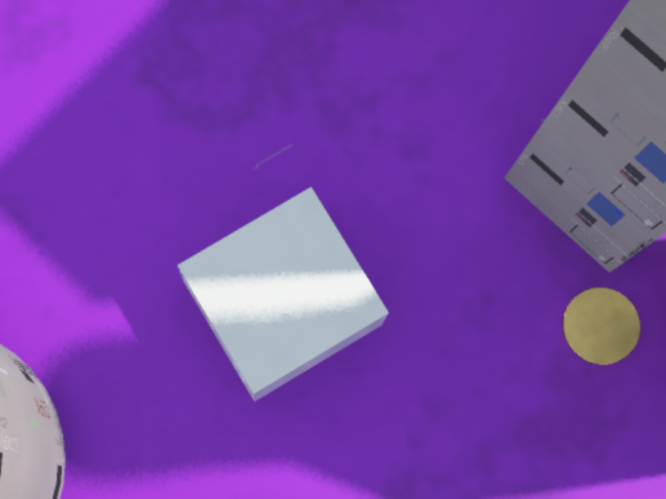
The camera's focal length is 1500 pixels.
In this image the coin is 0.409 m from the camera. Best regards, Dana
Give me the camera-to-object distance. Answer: 0.409 m.
